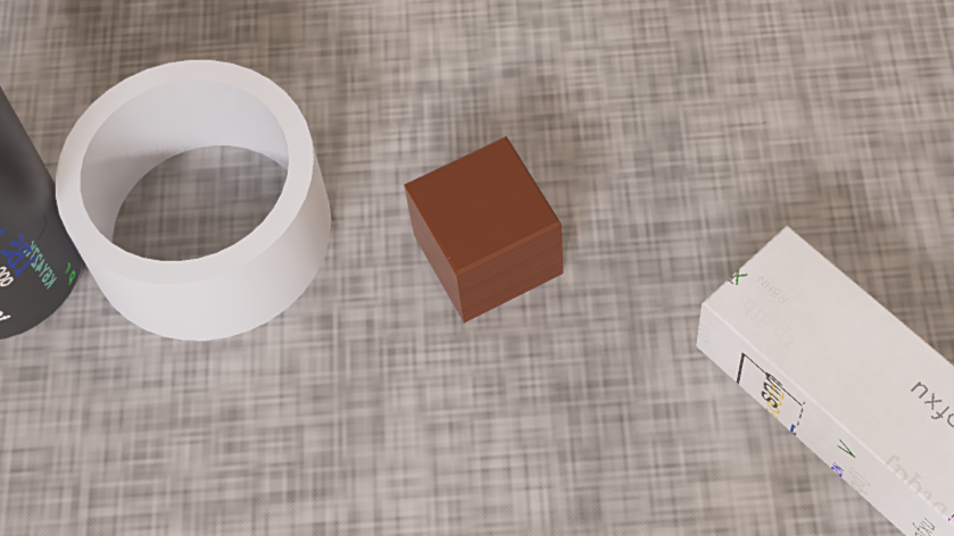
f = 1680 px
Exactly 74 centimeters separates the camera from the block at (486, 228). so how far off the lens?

The camera is 74 centimeters from the block at (486, 228).

